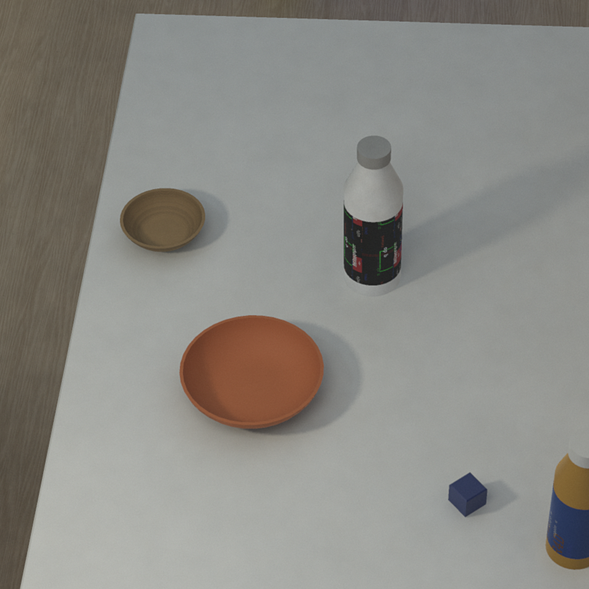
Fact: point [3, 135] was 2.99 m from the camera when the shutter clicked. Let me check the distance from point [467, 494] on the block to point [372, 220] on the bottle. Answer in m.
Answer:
0.27
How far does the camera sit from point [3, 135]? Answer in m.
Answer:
2.99
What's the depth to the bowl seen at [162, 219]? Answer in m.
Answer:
1.88
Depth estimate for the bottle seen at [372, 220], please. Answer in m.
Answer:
1.74
